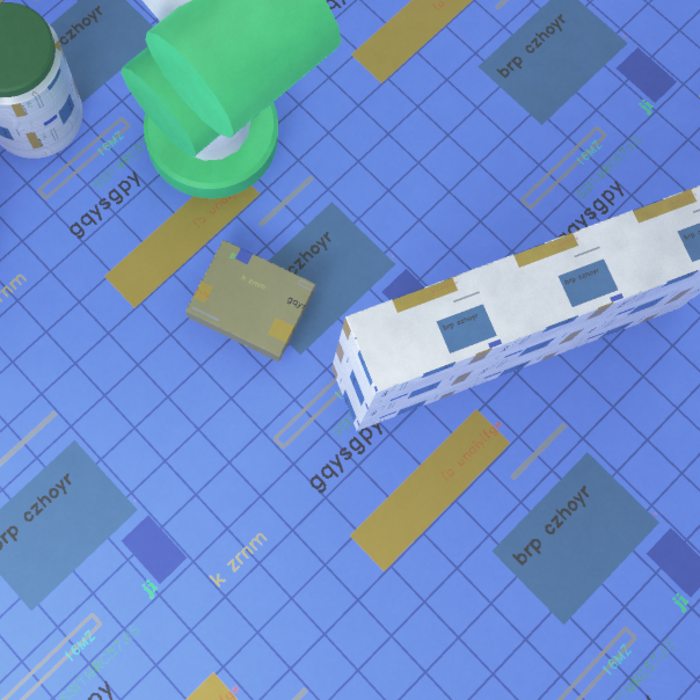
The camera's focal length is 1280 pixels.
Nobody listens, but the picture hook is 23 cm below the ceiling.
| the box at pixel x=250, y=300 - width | 9 cm |
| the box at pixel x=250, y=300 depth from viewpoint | 107 cm |
